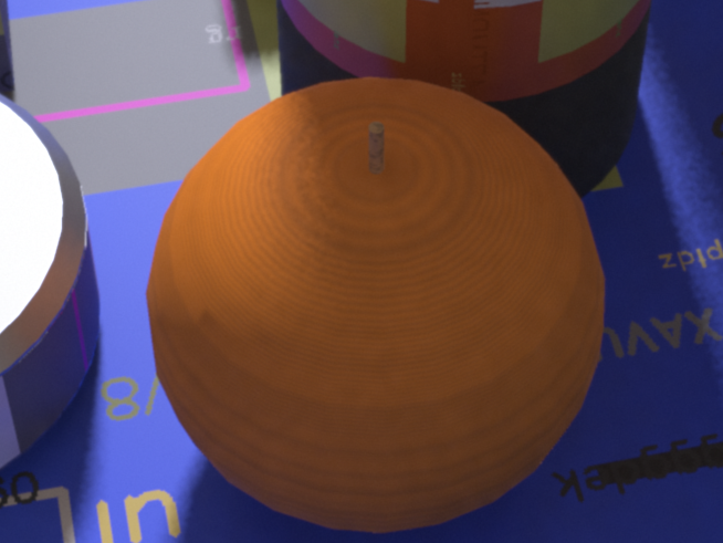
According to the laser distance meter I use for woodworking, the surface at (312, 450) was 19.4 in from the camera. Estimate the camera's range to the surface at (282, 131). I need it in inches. Approximately 20 in
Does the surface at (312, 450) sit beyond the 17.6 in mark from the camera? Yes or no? Yes
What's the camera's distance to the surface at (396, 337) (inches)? Approximately 18.9 in
